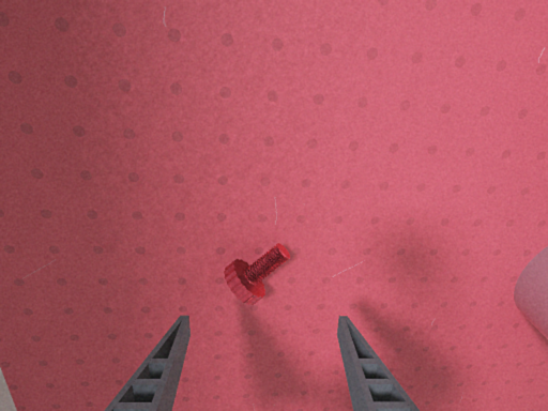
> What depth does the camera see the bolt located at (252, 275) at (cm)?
around 21.5 cm
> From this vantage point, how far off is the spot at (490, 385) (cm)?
around 33.4 cm
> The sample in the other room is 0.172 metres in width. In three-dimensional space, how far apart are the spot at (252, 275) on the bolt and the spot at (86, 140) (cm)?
around 11.6 cm
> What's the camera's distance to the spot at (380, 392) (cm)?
around 13.2 cm
